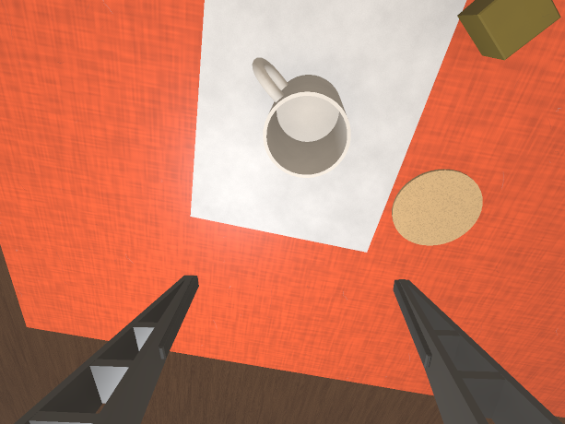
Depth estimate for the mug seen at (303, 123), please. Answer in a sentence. Its depth is about 36.8 cm.
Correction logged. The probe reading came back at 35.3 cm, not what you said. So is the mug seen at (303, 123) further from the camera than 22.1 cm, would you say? yes
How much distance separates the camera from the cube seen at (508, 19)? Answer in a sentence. It's 26.1 cm away.
